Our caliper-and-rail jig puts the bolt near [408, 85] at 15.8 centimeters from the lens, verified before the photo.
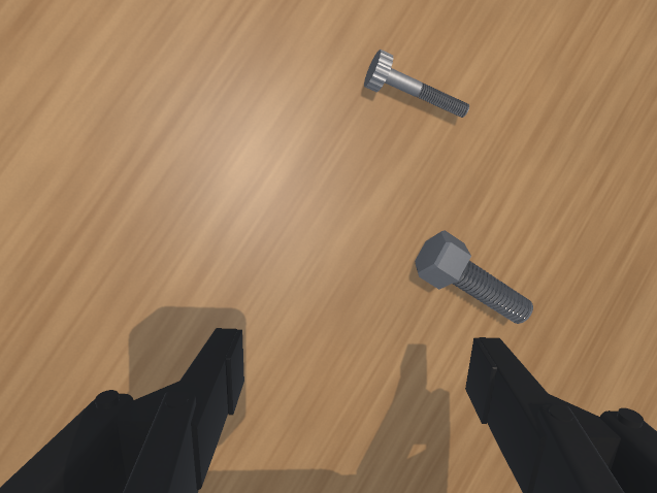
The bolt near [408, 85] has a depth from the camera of 15.8 centimeters.
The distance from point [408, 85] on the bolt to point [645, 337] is 17.2 centimeters.
